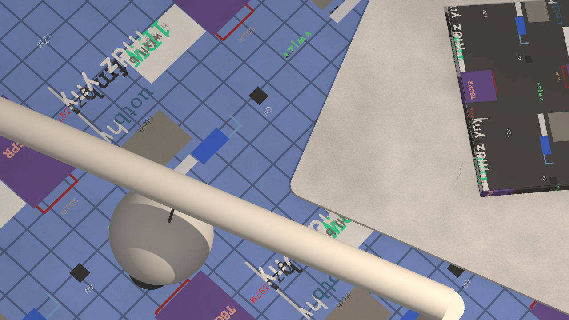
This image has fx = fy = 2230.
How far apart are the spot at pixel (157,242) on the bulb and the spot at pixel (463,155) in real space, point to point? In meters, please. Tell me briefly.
Around 0.382 metres.
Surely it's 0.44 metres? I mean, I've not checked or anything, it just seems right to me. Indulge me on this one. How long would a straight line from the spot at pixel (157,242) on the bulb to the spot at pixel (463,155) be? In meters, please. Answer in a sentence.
The distance is about 0.382 metres.
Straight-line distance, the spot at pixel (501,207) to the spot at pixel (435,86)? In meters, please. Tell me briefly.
Straight line: 0.097 metres.
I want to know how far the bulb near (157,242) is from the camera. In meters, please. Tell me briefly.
1.185 metres or so.
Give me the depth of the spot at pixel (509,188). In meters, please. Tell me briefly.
About 1.499 metres from the camera.
